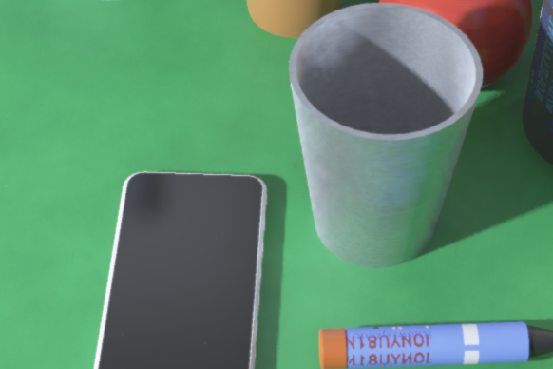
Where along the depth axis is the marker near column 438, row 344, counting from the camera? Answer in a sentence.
The z-distance from the camera to the marker near column 438, row 344 is 617 mm.
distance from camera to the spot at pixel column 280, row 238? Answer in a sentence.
The distance between the lens and the spot at pixel column 280, row 238 is 677 mm.
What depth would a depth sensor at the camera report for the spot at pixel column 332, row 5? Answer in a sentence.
The distance from the camera to the spot at pixel column 332, row 5 is 759 mm.
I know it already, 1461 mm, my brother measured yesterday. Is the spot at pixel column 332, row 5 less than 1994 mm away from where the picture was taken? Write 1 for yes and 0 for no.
1
